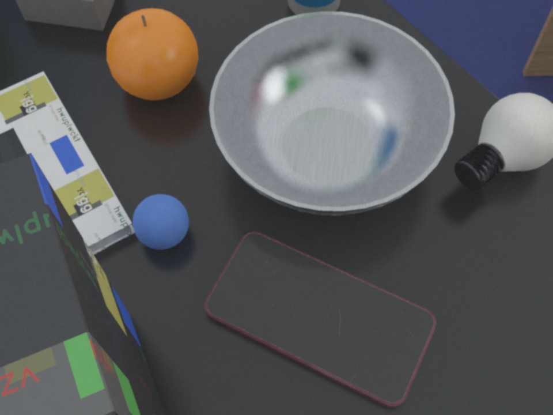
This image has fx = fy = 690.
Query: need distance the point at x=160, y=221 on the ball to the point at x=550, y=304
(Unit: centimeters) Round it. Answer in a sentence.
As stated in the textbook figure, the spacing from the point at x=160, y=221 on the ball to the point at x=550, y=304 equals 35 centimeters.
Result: It comes to 35 centimeters.
